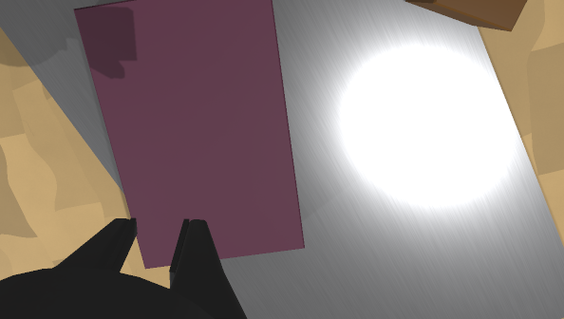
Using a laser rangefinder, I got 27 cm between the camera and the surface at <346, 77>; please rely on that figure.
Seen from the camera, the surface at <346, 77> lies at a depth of 27 cm.
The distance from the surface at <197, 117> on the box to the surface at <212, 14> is 5.6 cm.
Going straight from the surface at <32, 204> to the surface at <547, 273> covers 36.8 cm.
